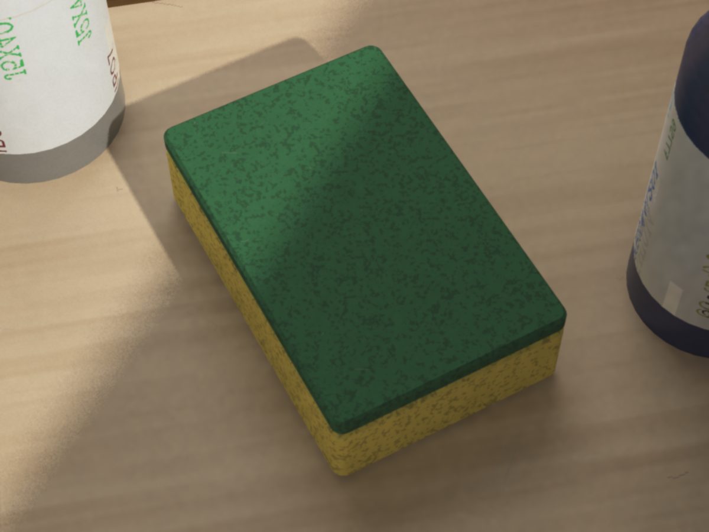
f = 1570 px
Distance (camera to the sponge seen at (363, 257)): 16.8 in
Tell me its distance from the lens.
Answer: 16.8 in
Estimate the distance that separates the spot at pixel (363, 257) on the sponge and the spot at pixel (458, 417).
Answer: ~2 in
